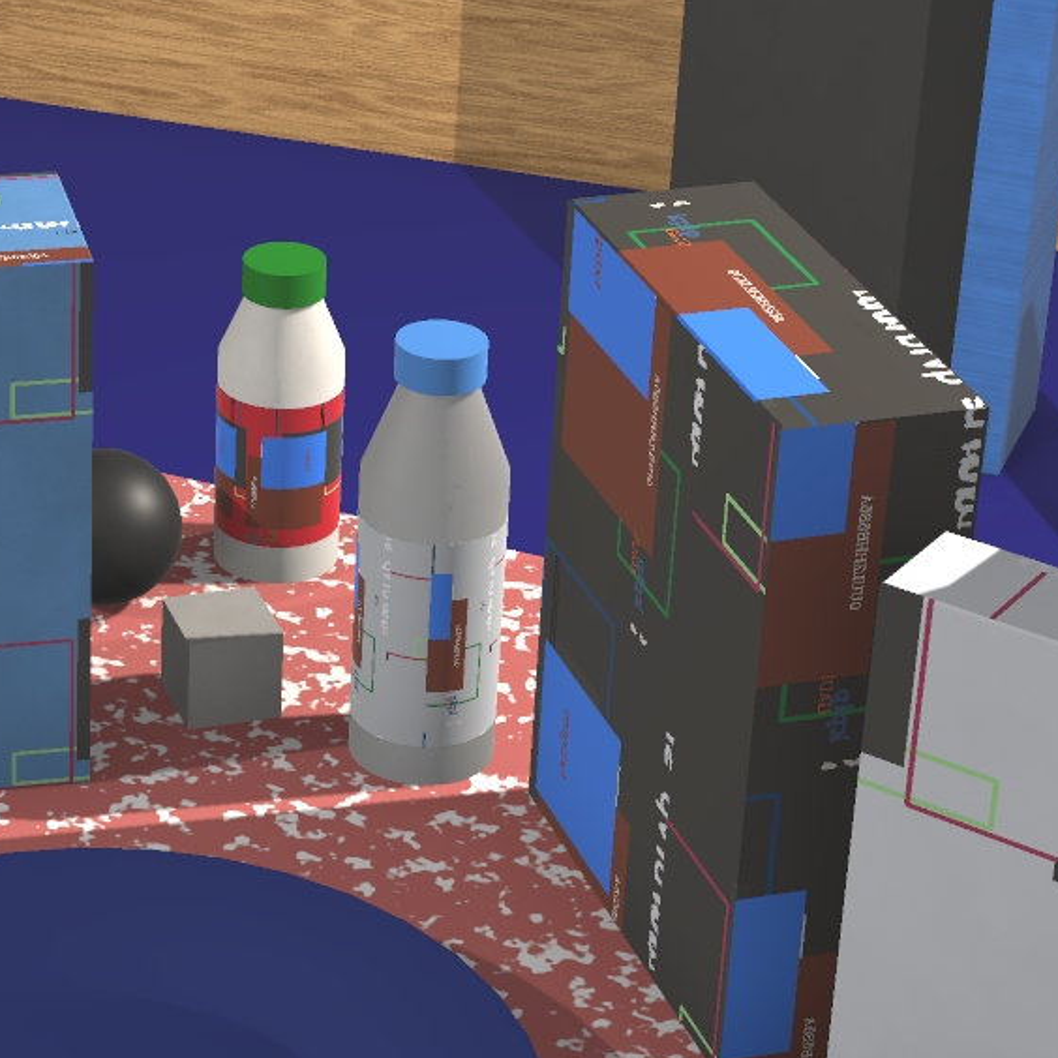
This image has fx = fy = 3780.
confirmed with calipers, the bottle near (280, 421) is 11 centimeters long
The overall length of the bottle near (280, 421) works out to 11 centimeters.
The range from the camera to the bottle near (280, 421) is 118.2 centimeters.
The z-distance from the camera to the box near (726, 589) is 93.4 centimeters.
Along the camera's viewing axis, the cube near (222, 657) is 111.8 centimeters out.
